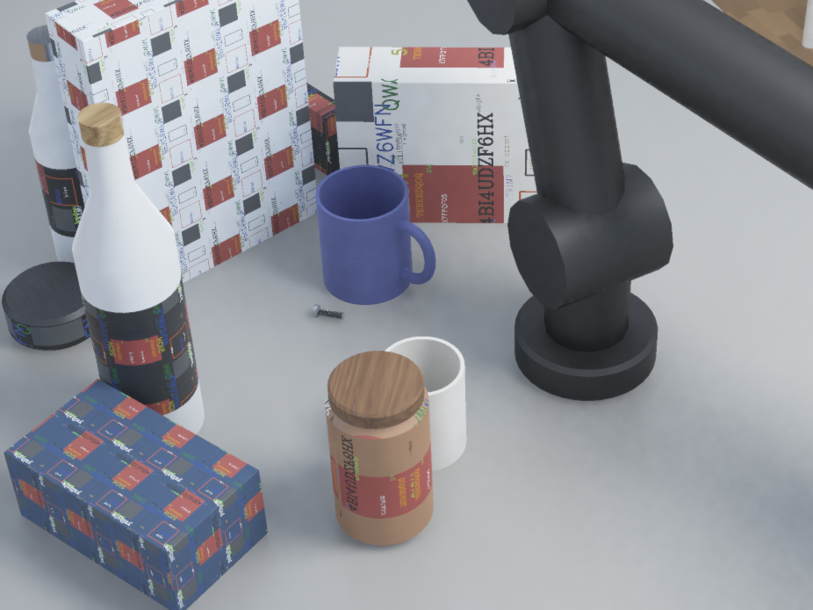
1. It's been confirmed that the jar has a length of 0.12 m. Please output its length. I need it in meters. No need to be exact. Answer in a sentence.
The longest visible dimension of the jar is 0.12 m.
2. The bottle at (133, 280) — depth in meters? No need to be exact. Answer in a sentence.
In camera coordinates, the bottle at (133, 280) has a depth of 0.98 m.
